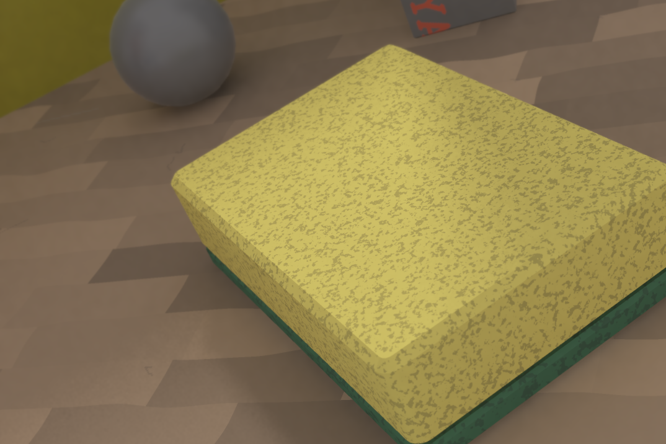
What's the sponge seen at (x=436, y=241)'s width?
Looks like 82mm.
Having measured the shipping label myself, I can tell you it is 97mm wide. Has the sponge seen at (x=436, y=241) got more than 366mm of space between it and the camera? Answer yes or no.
no
